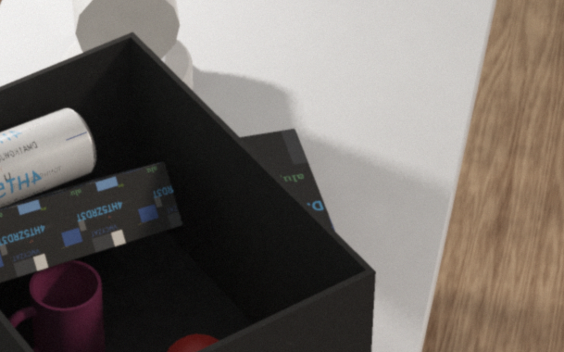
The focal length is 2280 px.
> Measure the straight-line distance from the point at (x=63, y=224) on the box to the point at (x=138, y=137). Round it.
roughly 0.2 metres
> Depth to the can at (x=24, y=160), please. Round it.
roughly 2.1 metres
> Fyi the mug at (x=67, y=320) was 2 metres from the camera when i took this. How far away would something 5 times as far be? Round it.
10 metres
